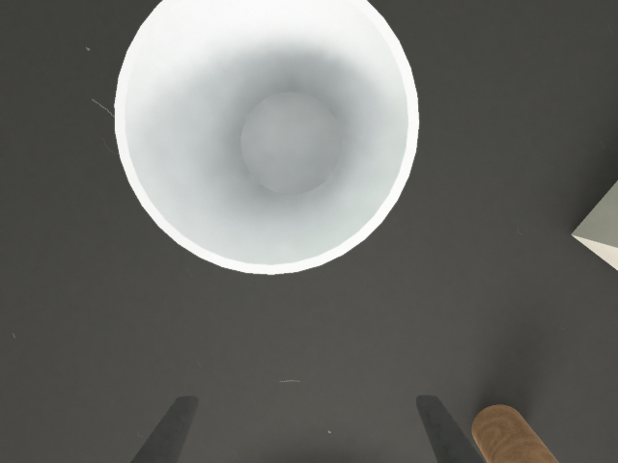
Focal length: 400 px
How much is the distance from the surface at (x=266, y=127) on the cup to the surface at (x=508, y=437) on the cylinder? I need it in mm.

about 225 millimeters

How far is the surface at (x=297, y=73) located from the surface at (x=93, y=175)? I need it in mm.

about 138 millimeters

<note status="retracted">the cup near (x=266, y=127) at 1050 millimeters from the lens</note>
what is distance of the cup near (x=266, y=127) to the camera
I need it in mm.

about 227 millimeters

